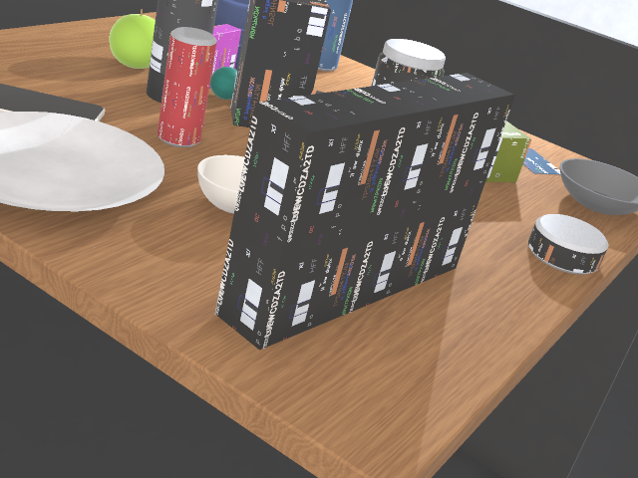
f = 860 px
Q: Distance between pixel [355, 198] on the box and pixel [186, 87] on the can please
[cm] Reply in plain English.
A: Looks like 36.6 centimetres.
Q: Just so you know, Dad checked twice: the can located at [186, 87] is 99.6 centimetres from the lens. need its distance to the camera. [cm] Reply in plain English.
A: According to the information above, 99.6 centimetres.
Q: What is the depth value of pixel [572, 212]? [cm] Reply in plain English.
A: The depth is 112.4 centimetres.
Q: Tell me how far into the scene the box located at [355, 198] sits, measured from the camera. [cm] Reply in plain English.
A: The depth is 71.2 centimetres.
